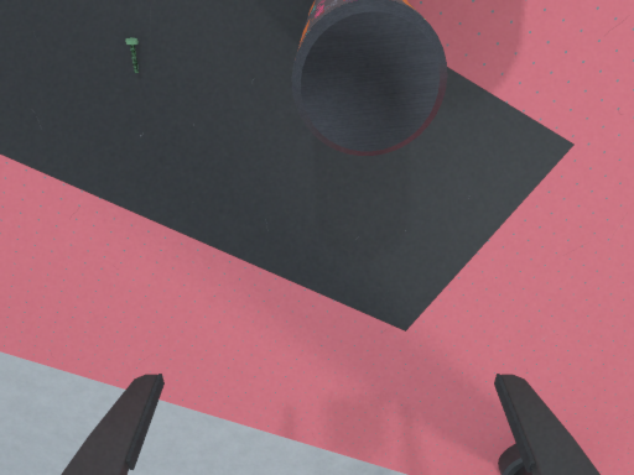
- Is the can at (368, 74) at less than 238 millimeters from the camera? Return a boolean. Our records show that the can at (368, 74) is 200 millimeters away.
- true
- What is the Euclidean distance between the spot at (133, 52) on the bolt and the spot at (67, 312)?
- 265 millimeters
